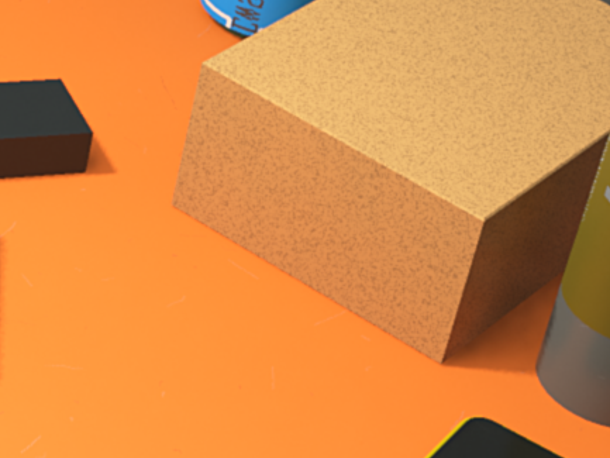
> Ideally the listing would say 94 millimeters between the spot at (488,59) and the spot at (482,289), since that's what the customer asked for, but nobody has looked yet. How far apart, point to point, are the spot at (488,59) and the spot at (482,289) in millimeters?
113
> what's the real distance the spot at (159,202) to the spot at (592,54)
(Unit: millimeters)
195
